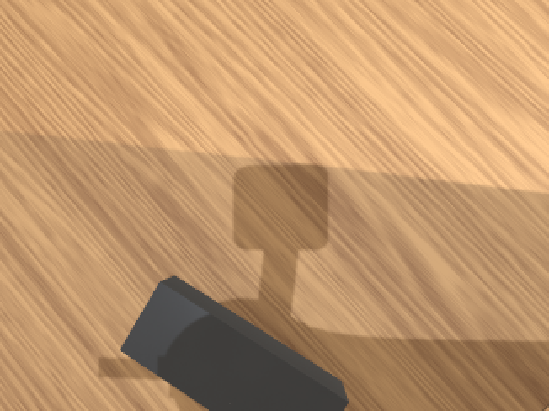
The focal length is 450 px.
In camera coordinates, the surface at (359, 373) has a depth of 20.8 cm.
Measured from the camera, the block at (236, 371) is 18.5 cm away.
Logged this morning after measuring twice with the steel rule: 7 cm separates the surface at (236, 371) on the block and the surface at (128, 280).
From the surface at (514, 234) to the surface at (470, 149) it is 4.2 cm.
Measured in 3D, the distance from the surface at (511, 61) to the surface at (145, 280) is 19.3 cm.
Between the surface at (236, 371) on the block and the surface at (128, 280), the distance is 7 cm.
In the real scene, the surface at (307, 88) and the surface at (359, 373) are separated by 13.2 cm, point to point.
